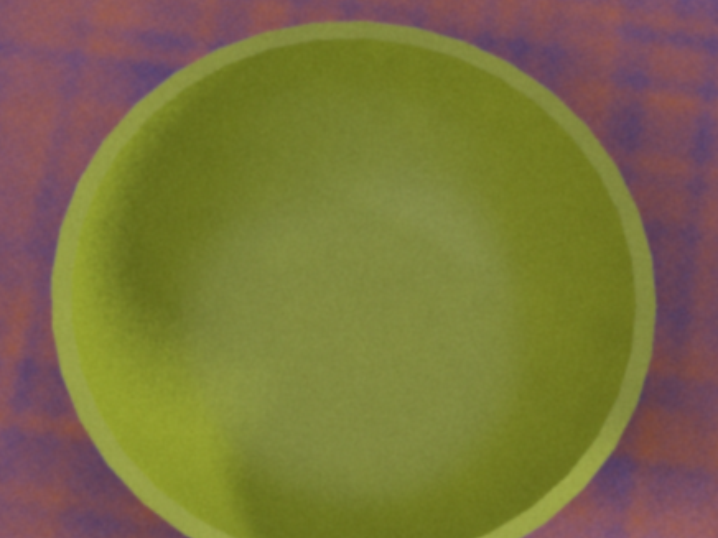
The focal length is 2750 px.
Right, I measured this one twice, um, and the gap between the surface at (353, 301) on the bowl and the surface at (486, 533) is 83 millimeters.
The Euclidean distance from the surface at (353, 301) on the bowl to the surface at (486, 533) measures 83 millimeters.
